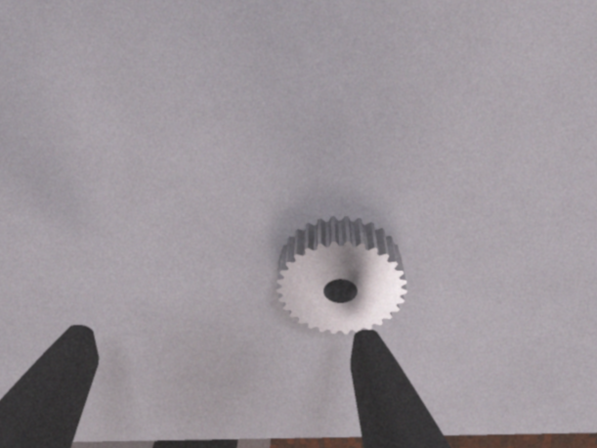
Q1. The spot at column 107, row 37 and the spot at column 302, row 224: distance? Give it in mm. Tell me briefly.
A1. Estimated: 71 mm.

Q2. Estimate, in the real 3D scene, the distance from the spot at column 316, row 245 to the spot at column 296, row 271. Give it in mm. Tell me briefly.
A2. Close to 10 mm.

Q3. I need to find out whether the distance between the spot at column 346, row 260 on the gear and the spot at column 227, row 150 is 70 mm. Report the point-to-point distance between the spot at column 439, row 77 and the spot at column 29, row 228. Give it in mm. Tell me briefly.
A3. 127 mm or so.

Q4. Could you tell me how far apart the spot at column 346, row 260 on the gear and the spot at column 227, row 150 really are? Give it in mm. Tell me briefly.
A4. Somewhere around 44 mm.

